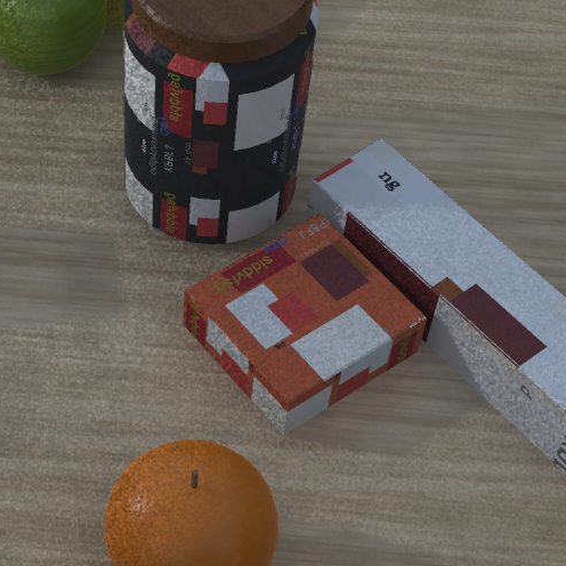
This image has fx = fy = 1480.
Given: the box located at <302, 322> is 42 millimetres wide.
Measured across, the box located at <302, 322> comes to 42 millimetres.
